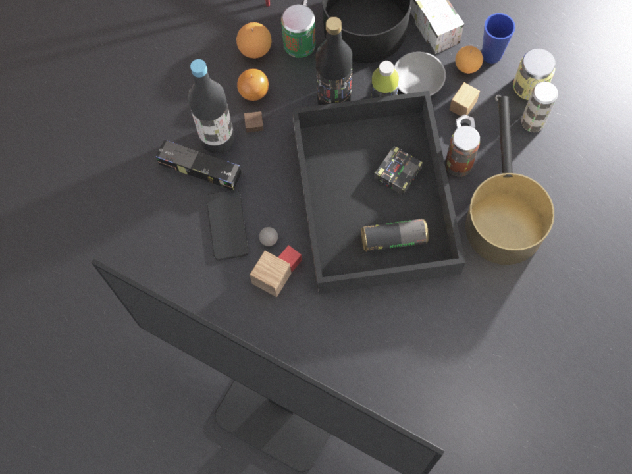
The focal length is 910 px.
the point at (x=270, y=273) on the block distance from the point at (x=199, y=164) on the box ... 0.3 m
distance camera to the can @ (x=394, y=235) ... 1.89 m
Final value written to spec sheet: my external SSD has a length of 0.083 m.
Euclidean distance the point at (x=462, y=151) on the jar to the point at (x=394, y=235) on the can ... 0.22 m
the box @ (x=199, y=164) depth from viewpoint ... 1.97 m
